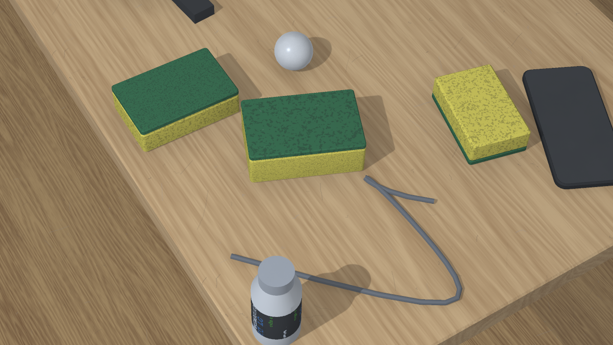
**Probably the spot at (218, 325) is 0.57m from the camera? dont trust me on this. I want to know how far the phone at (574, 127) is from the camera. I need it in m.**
1.112m

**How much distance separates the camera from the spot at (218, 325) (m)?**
1.904m

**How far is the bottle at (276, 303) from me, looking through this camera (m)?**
0.912m

